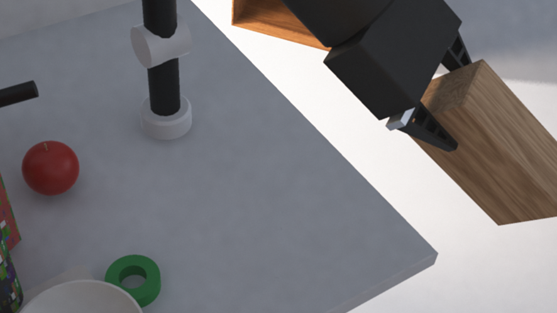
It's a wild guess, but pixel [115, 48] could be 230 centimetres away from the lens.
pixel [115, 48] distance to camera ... 112.2 centimetres.
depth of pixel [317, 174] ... 95.4 centimetres.
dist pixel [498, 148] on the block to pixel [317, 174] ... 48.7 centimetres.
